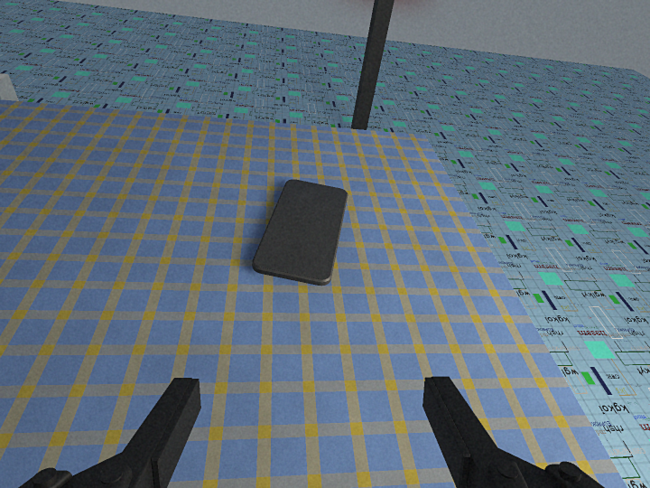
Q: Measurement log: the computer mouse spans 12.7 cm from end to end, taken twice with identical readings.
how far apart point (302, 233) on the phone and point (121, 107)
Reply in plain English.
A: Taking depth into account, point (302, 233) on the phone and point (121, 107) are 258.2 cm apart.
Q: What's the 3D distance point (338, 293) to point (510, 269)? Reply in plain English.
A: Measured point to point, point (338, 293) and point (510, 269) are 169.1 cm apart.
